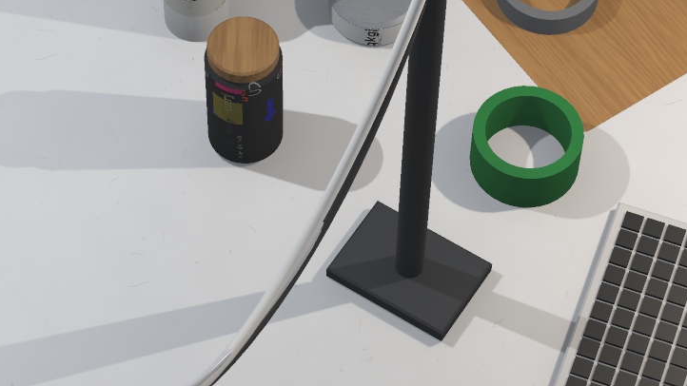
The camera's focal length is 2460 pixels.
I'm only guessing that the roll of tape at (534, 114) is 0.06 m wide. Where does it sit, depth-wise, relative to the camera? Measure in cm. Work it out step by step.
Real size ~ 9.5 cm
Opposite edges: (472, 137), (579, 156)
Apparent size = sqrt((579 - 472)**2 + (156 - 137)**2) = 109 px
Distance = focal length * real size / apparent size = 2460 * 9.5 / 109 = 214.4 cm
